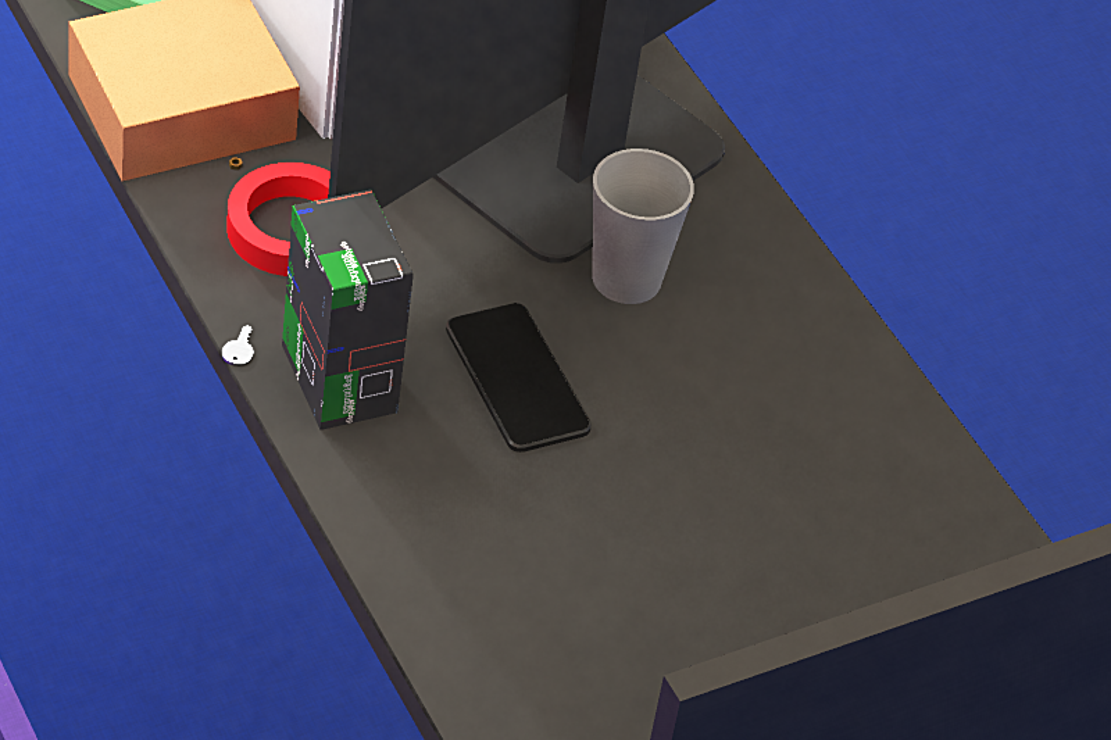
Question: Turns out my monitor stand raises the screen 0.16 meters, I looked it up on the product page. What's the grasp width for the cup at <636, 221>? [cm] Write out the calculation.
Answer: Depth ≈ 266.5 cm
Endpoints: (593, 226), (681, 226)
Span in pixels = 681 - 593 = 88 px
Focal length ≈ 3390 px
Actual span = depth * span in pixels / focal length = 266.5 * 88 / 3390 = 6.9 cm
